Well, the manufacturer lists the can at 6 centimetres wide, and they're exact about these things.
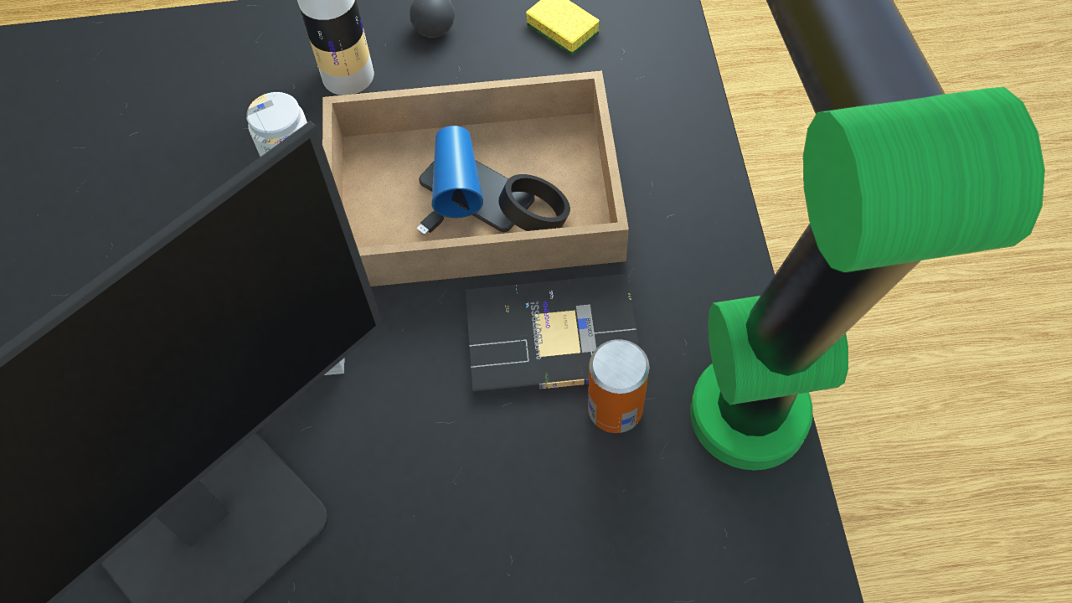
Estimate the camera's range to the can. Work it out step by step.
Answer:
Physical size: about 6.0 cm, as given
Opposite edges: (589, 385), (646, 387)
Apparent size = sqrt((646 - 589)^2 + (387 - 385)^2) = 57 px
Focal length: about 1020 px
Distance from the camera = focal length * physical size / apparent size = 1020 * 6.0 / 57 = 107.4 cm
